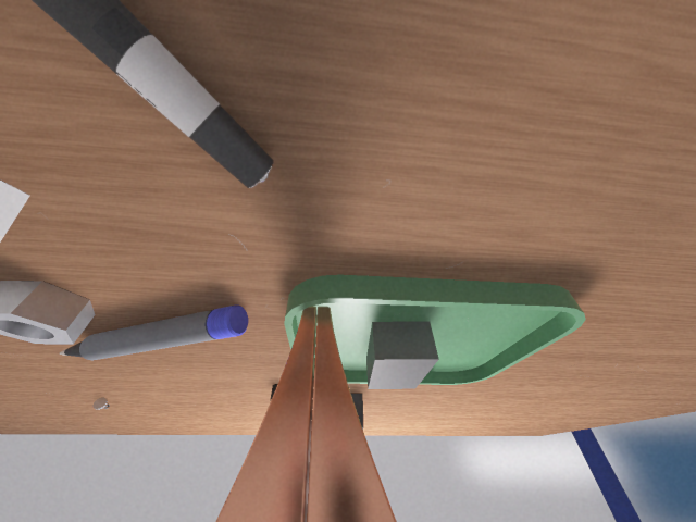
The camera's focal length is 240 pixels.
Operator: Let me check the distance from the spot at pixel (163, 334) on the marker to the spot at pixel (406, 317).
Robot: 13 centimetres
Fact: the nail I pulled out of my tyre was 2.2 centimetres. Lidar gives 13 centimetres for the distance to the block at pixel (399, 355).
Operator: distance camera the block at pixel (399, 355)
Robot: 13 centimetres
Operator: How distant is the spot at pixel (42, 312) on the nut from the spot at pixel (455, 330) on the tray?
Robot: 21.2 centimetres
